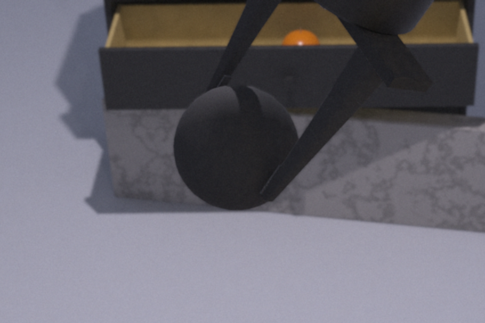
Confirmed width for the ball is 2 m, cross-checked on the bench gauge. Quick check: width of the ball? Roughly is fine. I think there's been a mix-up: it looks like 2 in, not 2 m.
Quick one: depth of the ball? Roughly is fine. The ball sits about 19 in away.
